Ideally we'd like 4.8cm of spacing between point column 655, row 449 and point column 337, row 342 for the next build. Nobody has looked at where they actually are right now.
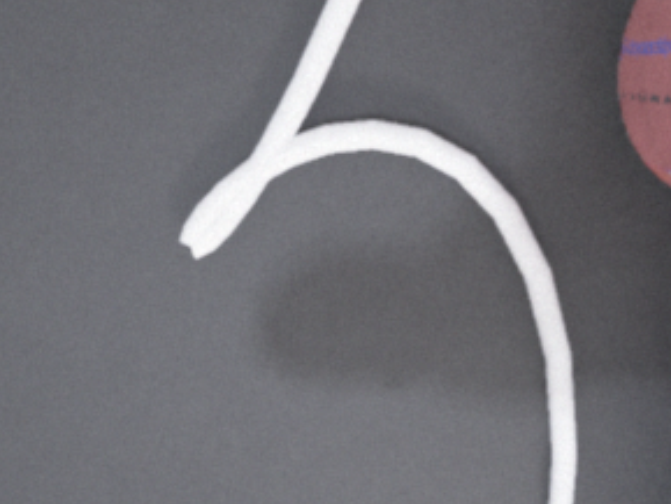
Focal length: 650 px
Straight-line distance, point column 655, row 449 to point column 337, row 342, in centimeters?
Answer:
9.5cm
